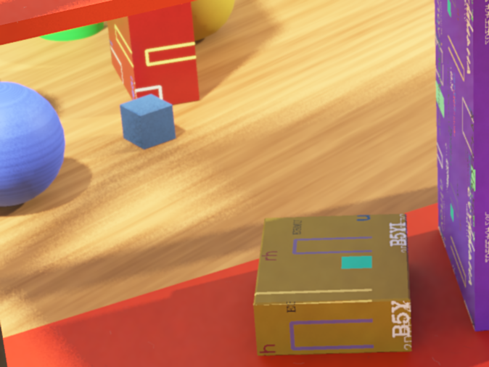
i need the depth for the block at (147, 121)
approx. 94 cm
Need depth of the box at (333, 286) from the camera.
approx. 72.9 cm
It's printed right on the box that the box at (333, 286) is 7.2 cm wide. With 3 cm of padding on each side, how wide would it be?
13.2 cm
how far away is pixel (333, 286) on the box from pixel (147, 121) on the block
approx. 26.8 cm
